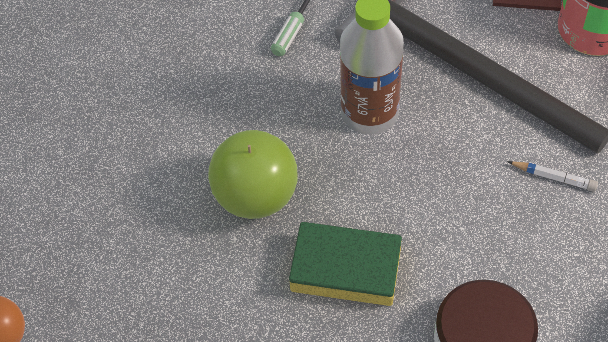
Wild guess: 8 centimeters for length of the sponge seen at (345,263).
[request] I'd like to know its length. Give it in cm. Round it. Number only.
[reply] 9
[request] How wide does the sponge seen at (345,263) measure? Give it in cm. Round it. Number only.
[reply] 6
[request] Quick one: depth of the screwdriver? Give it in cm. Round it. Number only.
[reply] 112
